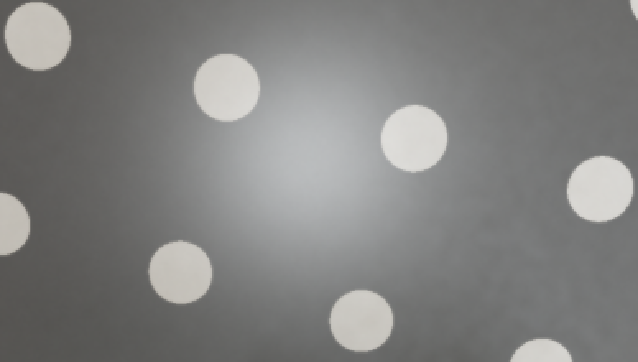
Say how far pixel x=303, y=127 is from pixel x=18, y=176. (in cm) Approx. 4 cm.
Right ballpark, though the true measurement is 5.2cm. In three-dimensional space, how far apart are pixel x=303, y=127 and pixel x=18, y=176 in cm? 5.2 cm.
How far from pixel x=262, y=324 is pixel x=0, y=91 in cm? Approx. 6.3 cm.
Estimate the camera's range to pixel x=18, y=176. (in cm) Approx. 15.9 cm.
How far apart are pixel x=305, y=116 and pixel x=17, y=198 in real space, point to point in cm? Approx. 5.4 cm.
